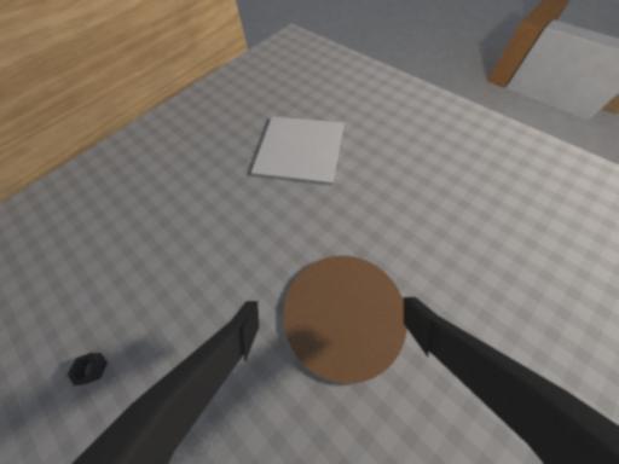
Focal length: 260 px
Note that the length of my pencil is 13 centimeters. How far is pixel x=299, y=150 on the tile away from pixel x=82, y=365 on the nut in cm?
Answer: 26.6
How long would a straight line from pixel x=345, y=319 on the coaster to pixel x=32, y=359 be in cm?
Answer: 25.1
